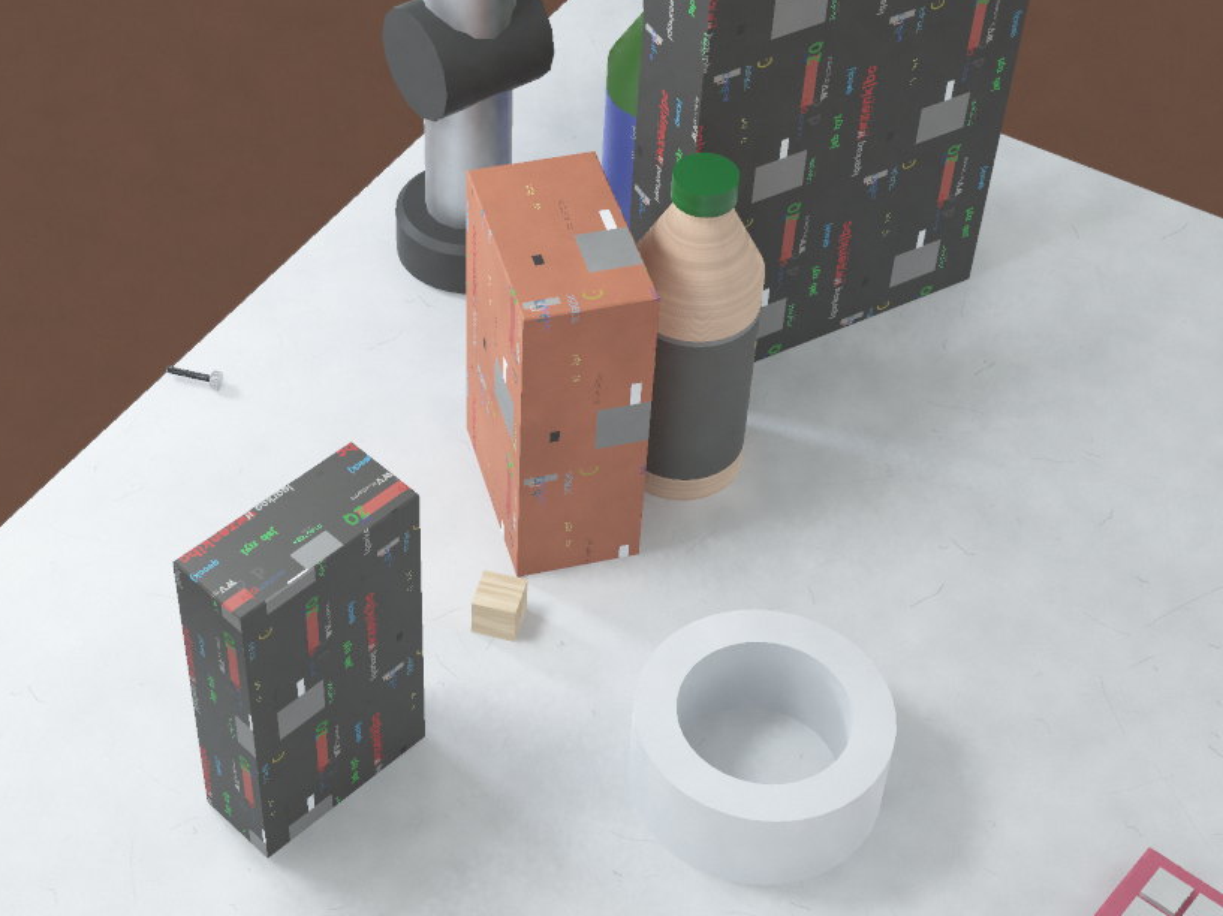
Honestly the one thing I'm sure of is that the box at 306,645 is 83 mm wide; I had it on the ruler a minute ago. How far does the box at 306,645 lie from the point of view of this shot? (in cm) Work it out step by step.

True size ≈ 8.3 cm (your figure)
Edges: (187, 667), (421, 633)
Size in pixels = √((421 - 187)² + (667 - 633)²) = 236 px
Focal length ≈ 2270 px
Distance = focal length × true size / size in pixels = 2270 × 8.3 / 236 = 79.8 cm
